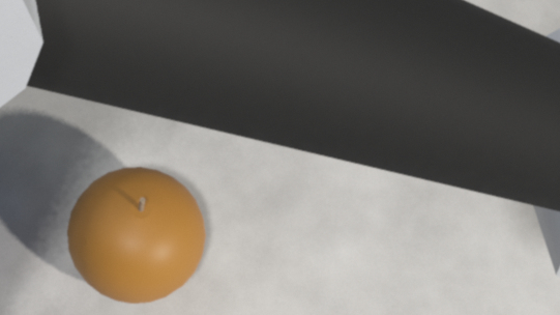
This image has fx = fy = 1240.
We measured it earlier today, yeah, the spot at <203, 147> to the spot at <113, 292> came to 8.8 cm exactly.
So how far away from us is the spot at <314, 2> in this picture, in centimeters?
About 20.7 cm.
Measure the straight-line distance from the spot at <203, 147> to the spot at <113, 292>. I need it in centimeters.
8.8 cm.
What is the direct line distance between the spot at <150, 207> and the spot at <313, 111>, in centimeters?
About 24.4 cm.
